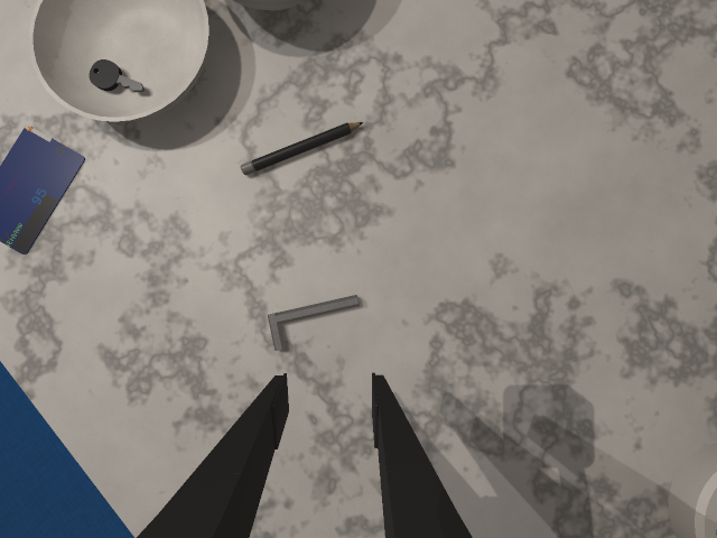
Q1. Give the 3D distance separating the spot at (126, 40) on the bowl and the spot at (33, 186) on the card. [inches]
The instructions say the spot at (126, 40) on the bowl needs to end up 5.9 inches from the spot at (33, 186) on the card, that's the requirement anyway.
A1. 5.2

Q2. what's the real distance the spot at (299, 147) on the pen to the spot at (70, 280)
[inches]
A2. 7.8

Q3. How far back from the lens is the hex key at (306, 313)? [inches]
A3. 8.6

